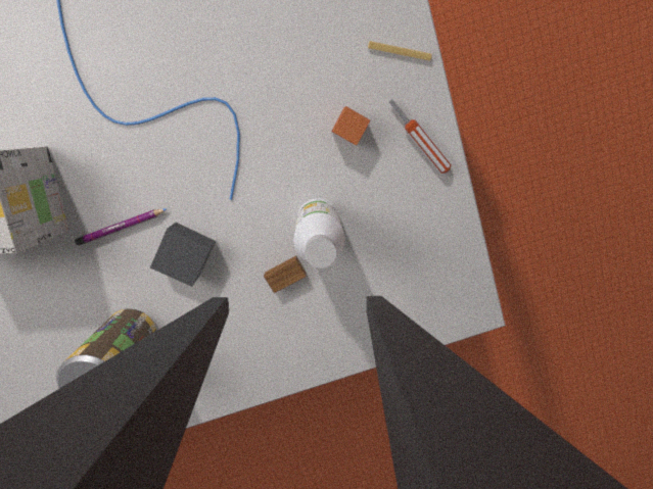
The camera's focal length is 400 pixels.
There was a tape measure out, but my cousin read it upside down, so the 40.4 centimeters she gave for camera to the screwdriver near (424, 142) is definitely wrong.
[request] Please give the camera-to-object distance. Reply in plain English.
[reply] It's roughly 47.4 centimeters from the lens.
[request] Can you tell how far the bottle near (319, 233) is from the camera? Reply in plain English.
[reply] Approximately 39.1 centimeters.
